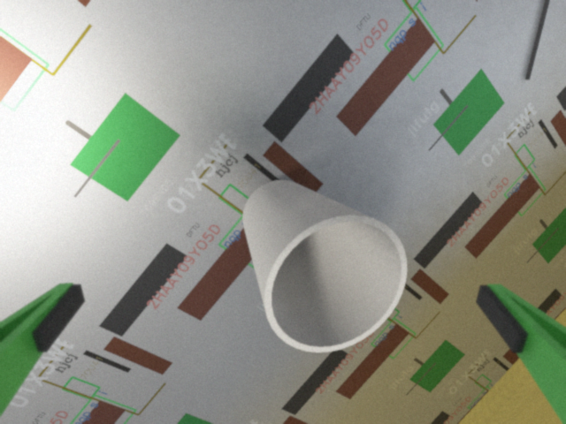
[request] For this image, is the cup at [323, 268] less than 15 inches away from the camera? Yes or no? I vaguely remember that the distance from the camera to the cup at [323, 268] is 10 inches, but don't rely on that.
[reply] Yes.
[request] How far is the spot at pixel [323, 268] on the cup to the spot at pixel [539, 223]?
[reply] 9 inches.
